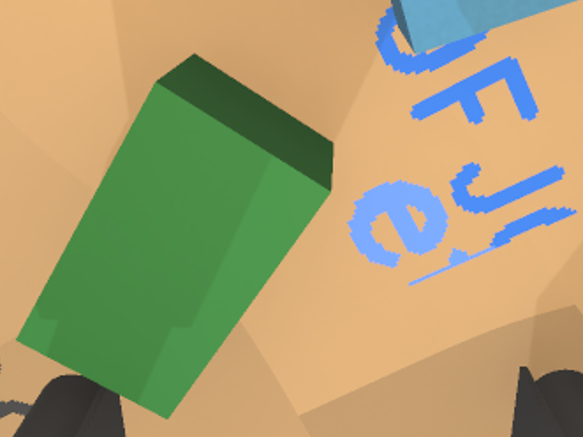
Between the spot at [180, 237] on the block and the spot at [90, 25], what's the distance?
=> Close to 36 mm.
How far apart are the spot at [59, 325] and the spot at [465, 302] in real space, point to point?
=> Around 66 mm.
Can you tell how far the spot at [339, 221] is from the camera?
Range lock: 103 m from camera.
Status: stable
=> I think there's been a mix-up: it looks like 103 mm, not 103 m.
